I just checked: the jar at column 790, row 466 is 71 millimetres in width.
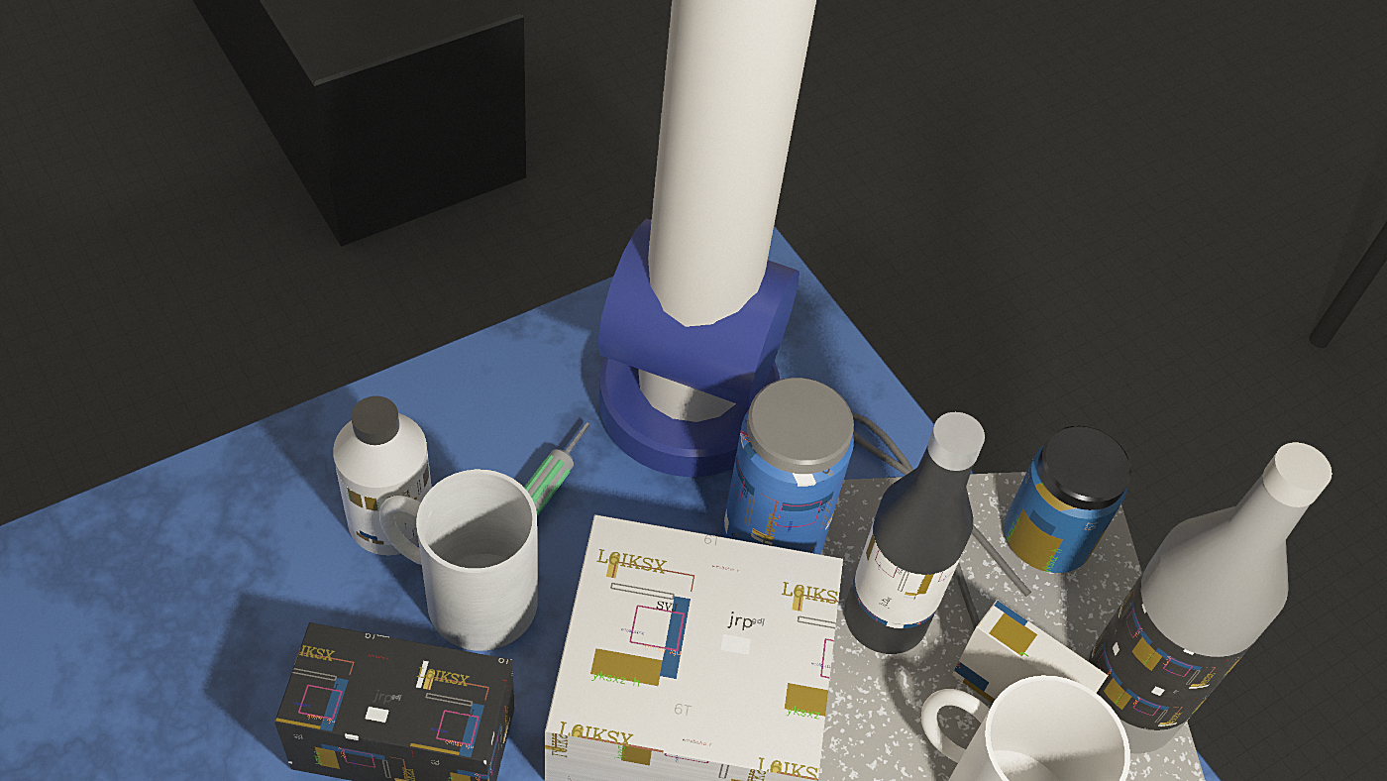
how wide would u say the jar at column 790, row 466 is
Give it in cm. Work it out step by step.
True size = 7.1 cm (given)
So the width is 7.1 cm.
